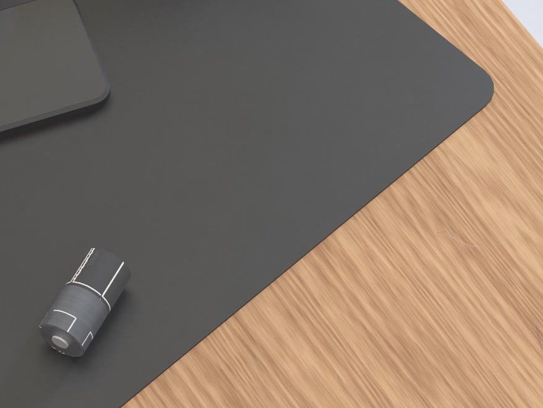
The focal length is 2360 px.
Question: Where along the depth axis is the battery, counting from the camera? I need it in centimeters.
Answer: 117.3 centimeters

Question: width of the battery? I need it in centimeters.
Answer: 2.6 centimeters

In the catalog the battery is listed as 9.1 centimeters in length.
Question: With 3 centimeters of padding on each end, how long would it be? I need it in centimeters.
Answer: 15.1 centimeters

